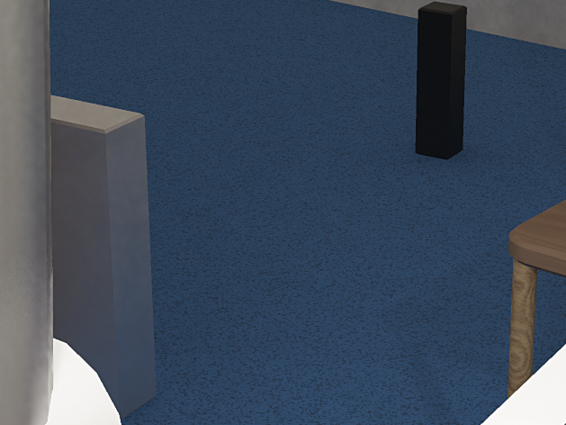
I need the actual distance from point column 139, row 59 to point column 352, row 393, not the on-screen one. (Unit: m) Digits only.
1.78
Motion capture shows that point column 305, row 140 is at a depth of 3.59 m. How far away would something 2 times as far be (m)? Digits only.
7.18
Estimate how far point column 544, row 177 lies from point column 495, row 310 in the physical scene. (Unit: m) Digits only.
0.63
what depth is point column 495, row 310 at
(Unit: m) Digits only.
2.8
